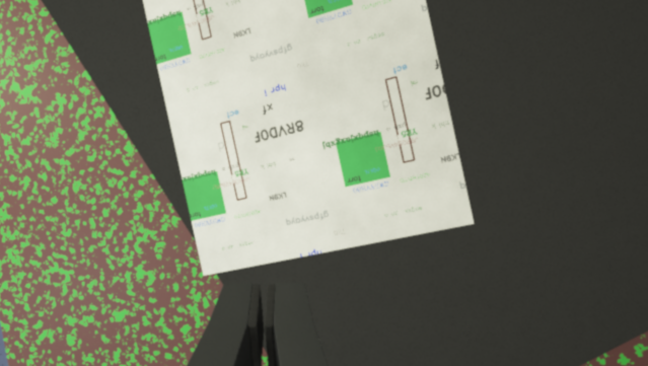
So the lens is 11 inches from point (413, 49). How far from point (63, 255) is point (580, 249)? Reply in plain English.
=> A straight line from point (580, 249) to point (63, 255) would be 14.7 inches long.
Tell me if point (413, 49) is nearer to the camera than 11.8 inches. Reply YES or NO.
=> YES
